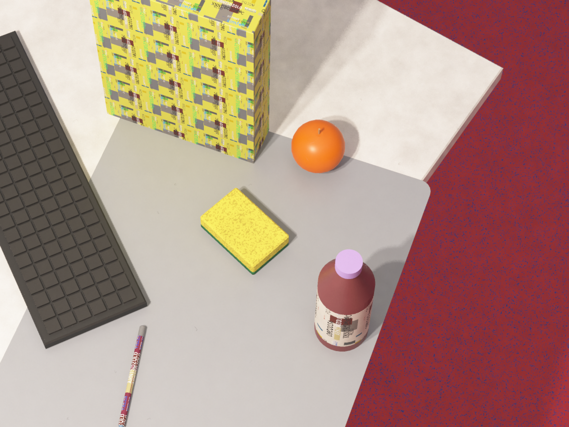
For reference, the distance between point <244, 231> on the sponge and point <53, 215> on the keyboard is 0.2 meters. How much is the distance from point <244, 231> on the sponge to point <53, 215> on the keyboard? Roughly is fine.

0.2 meters

